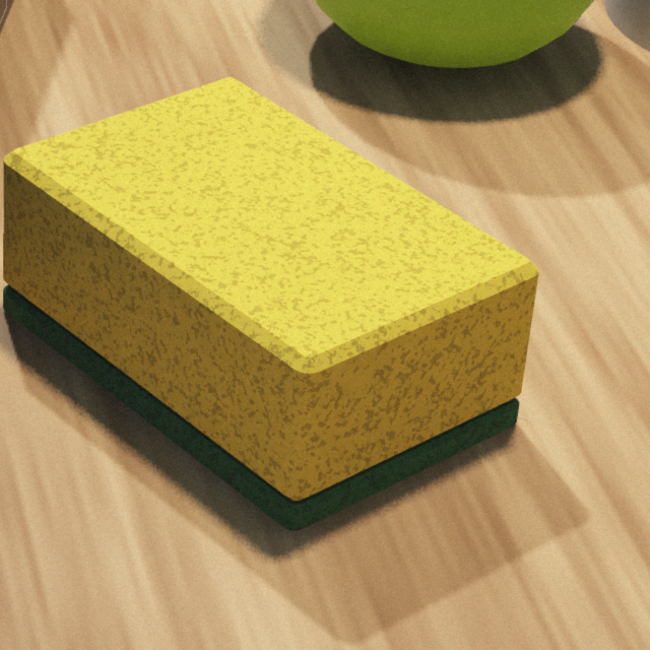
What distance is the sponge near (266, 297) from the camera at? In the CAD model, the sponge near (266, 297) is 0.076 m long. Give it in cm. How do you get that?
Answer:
Real span = 7.6 cm (your figure)
Edges: (13, 151), (483, 440)
Apparent span = √((483 - 13)² + (440 - 151)²) = 552 px
Focal length ≈ 2420 px
Distance from the camera = focal length × real span / apparent span = 2420 × 7.6 / 552 = 33.3 cm
